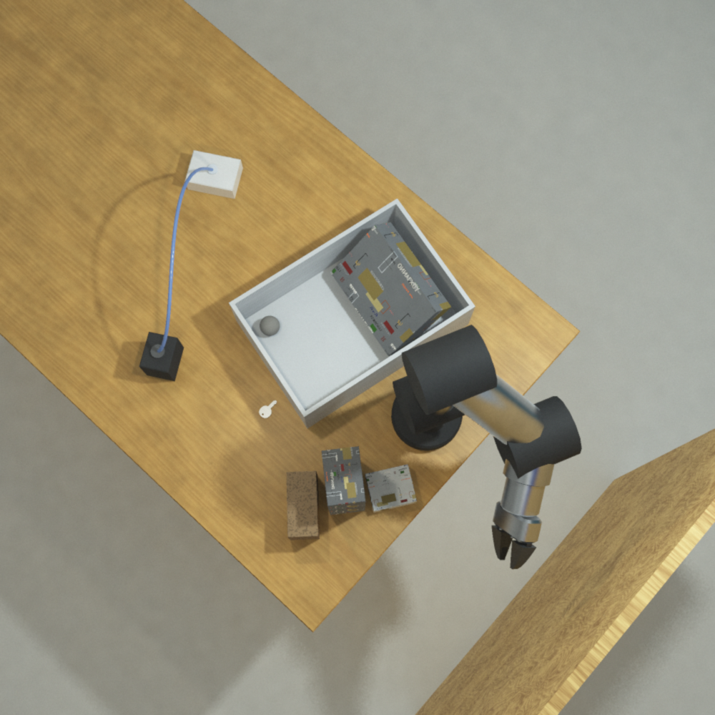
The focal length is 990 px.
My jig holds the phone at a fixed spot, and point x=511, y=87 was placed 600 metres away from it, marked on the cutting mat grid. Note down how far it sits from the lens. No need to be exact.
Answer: About 2.9 metres, going by the photo. Is 600 metres a typo?
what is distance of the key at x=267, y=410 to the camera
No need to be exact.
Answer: It's about 1.9 metres away.
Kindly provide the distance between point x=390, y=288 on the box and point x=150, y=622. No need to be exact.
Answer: About 1.2 metres apart.
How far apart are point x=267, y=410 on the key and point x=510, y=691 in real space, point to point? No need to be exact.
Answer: About 0.7 metres apart.
